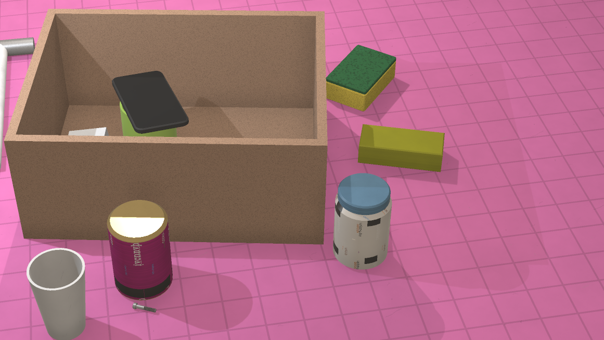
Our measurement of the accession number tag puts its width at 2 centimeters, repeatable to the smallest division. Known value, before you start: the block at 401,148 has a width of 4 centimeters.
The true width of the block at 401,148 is 4 centimeters.
